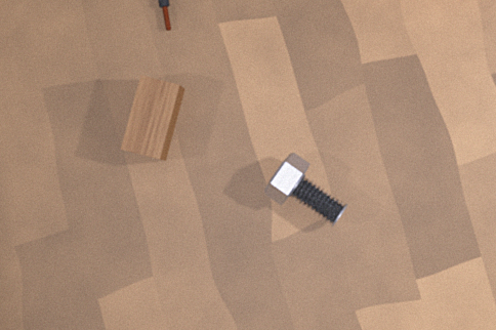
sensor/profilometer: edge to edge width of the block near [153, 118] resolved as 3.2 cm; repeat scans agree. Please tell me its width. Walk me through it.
Physical span ≈ 3.2 cm (given)
Answer: 3.2 cm
